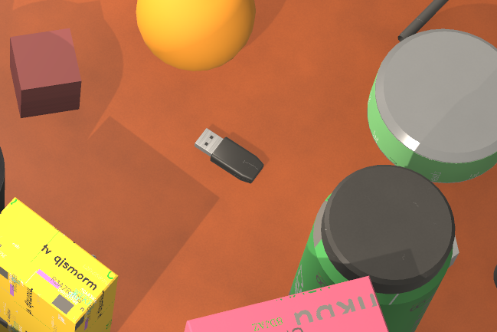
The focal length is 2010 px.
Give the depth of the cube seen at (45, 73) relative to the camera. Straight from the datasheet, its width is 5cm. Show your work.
Physical size = 5.0 cm, as given
Endpoints: (12, 78), (78, 67)
Size in the image = sqrt((78 - 12)^2 + (78 - 67)^2) = 67 px
Depth = focal length * physical size / size in the image = 2010 * 5.0 / 67 = 150.0 cm
